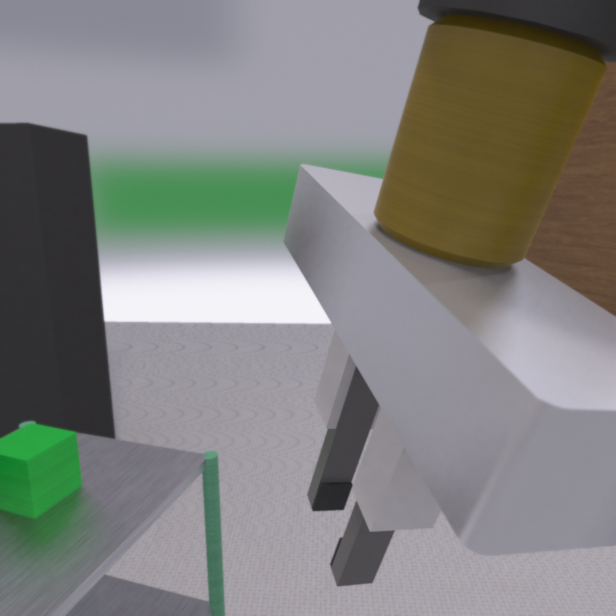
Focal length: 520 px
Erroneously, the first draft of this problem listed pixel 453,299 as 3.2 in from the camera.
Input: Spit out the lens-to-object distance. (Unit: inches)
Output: 4.4
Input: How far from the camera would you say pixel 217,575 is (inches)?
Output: 22.1
